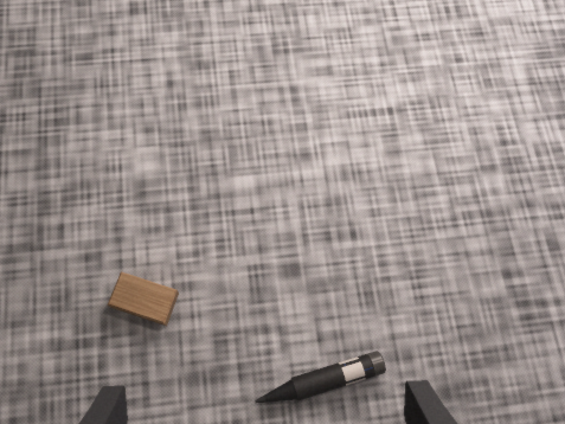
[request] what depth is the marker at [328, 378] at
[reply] 40.7 cm
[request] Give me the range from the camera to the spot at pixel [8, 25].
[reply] 49.9 cm
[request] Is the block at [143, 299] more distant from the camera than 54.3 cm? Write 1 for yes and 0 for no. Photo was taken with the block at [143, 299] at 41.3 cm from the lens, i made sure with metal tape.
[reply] 0
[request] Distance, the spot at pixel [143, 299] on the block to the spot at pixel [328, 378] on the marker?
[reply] 15.5 cm
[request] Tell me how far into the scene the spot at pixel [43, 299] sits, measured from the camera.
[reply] 42.4 cm
